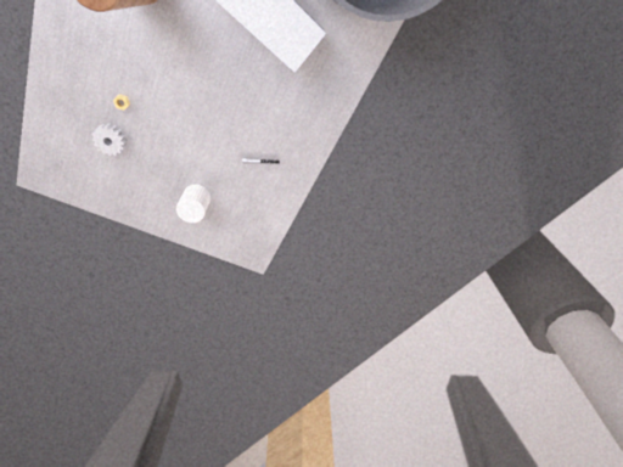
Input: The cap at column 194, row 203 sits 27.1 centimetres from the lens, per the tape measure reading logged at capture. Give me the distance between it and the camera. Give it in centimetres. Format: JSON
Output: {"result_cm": 27.1}
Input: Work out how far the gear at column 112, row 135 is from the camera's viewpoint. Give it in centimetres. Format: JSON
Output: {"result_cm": 25.9}
